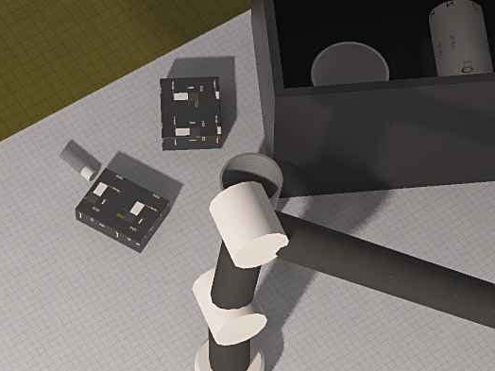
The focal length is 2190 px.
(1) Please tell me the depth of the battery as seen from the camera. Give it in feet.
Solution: Roughly 8.6 feet.
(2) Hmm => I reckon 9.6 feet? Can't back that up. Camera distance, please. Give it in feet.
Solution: Looks like 8.6 feet.
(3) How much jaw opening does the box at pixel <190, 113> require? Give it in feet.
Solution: It's about 0.2 feet across.
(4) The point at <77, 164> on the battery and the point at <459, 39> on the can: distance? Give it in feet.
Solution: approx 1.6 feet
